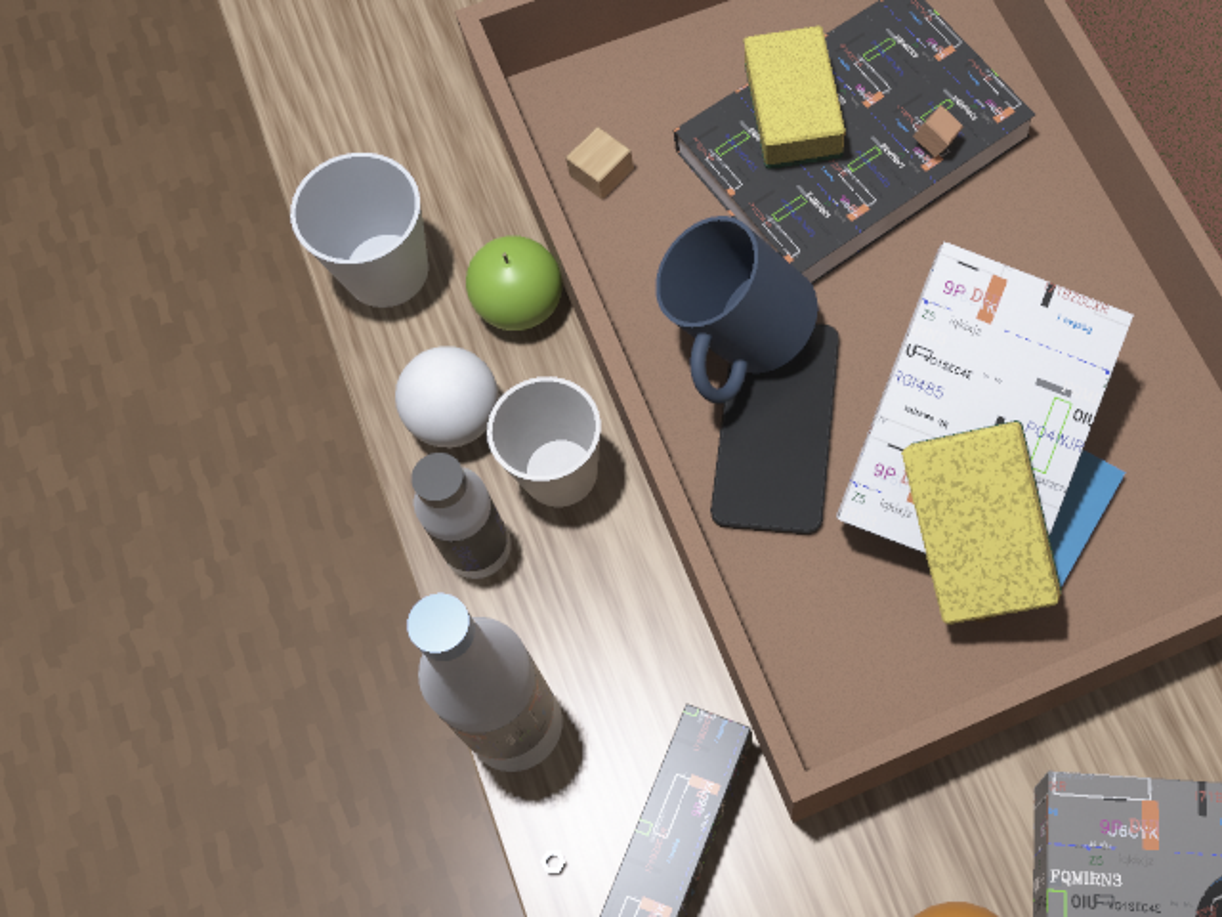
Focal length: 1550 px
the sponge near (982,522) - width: 7 centimeters
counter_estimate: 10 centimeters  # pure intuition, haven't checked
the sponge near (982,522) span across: 7 centimeters
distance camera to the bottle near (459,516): 92 centimeters
